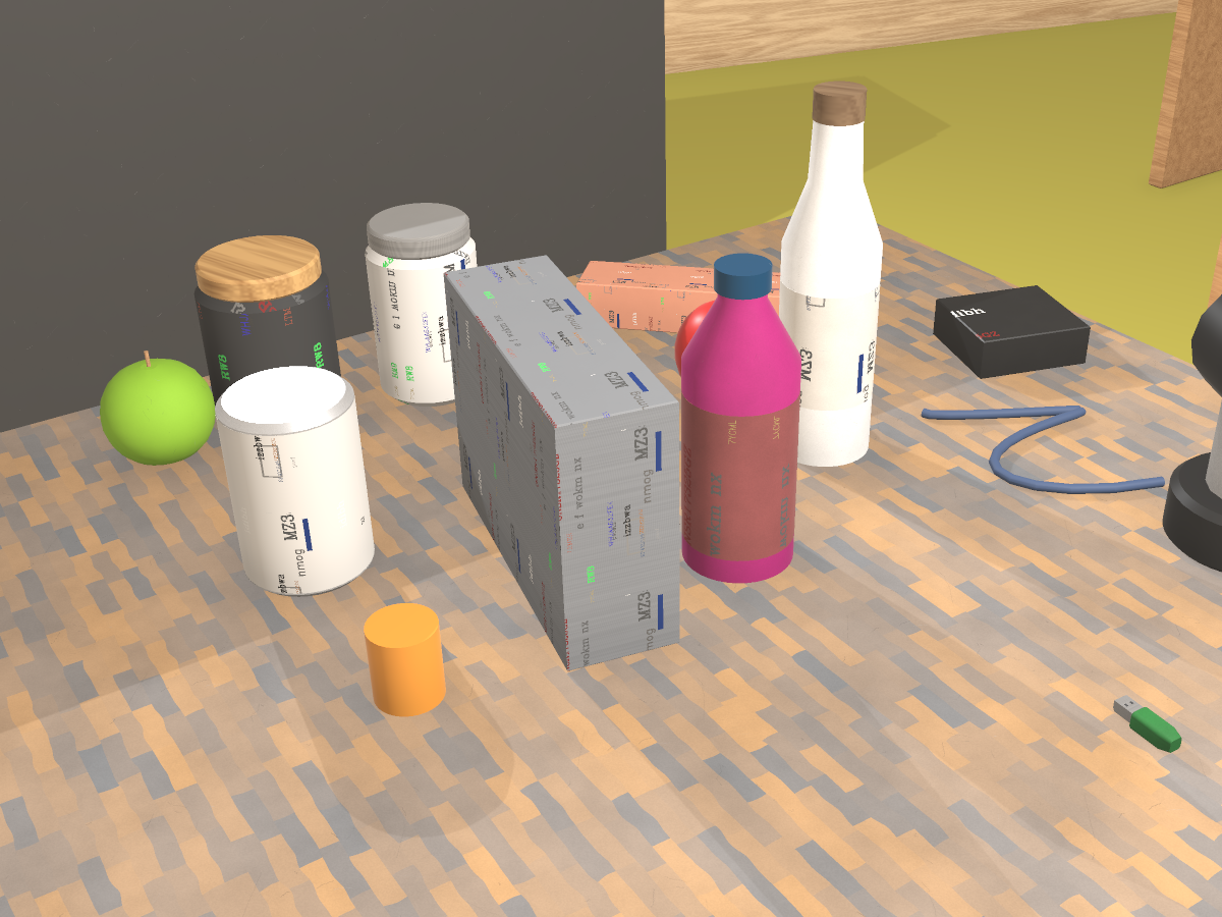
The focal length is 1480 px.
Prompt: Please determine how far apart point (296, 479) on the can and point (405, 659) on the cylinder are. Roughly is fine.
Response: ~0.13 metres

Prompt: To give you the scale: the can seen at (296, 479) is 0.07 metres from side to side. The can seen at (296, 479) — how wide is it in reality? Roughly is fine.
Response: 0.07 metres

